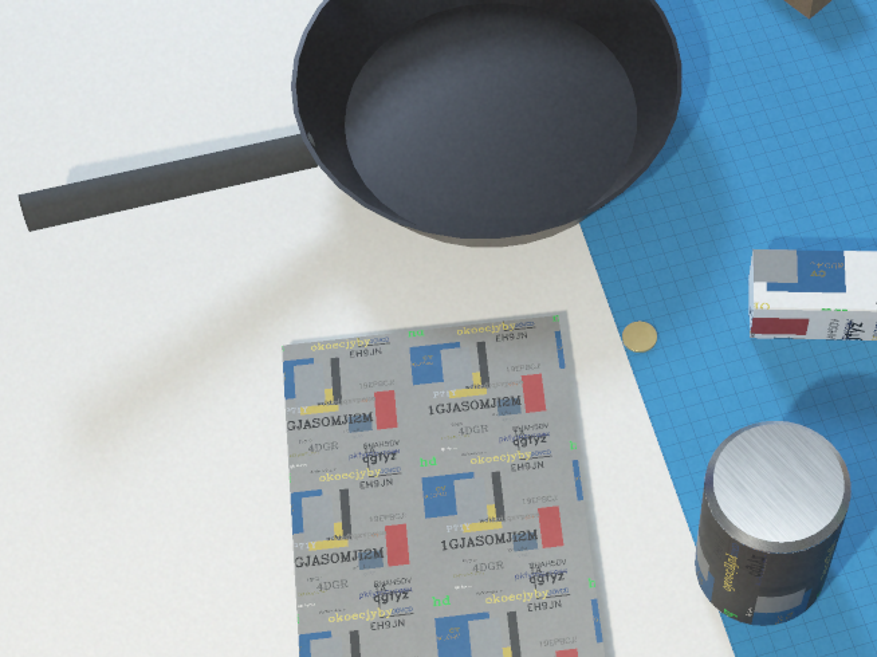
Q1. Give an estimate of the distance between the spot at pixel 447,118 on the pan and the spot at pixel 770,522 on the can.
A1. As the crow flies, the spot at pixel 447,118 on the pan to the spot at pixel 770,522 on the can is 391 millimetres.

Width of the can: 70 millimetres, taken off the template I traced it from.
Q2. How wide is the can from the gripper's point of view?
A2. Edge to edge, the can spans 70 millimetres.

